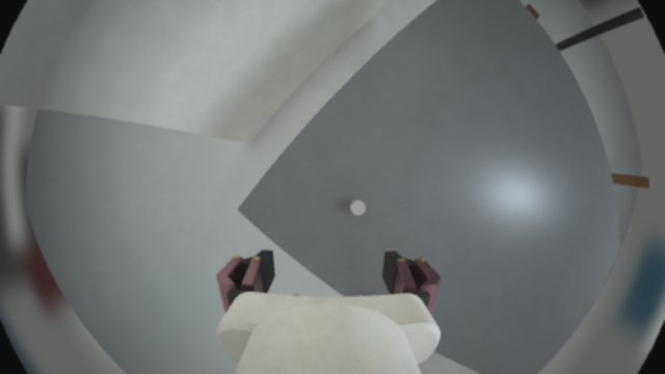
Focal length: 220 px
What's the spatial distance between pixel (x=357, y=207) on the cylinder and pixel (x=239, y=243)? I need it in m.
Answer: 1.018
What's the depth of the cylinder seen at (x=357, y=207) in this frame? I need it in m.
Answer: 0.427
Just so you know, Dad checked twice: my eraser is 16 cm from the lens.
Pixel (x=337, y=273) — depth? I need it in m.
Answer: 0.465
